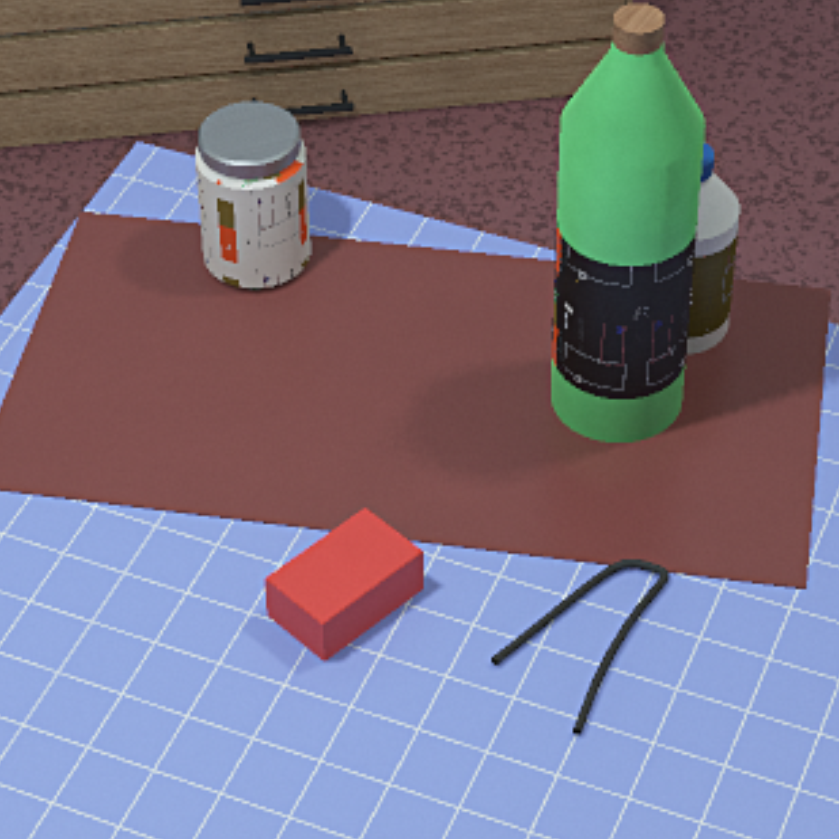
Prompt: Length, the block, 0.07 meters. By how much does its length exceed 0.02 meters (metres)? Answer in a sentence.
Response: Going by the figure you gave, it's 0.05 meters.

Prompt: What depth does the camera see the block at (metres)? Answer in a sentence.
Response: The depth is 1.17 meters.

